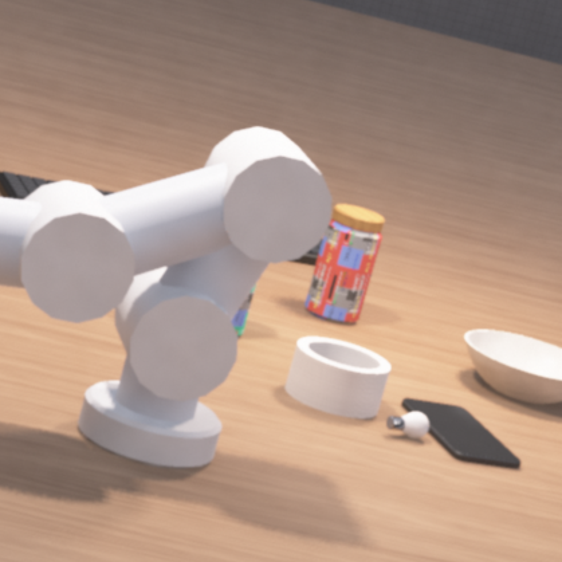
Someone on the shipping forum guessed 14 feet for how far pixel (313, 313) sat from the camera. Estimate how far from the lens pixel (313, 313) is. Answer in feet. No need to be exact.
8 feet
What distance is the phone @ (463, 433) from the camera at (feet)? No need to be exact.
7 feet
